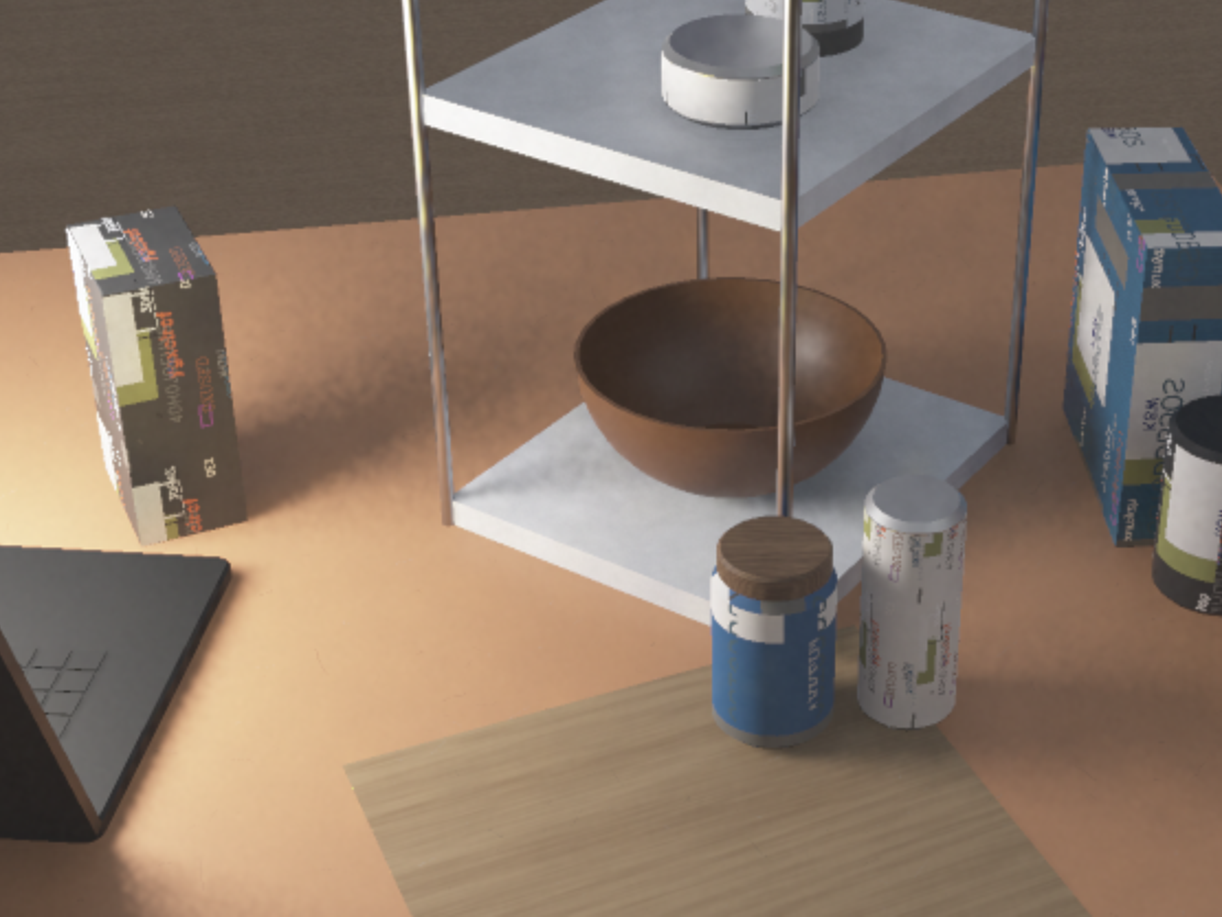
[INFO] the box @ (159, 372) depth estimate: 1.303m.
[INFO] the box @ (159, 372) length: 0.192m.
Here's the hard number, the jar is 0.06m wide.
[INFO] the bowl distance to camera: 1.414m.
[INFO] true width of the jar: 0.06m.
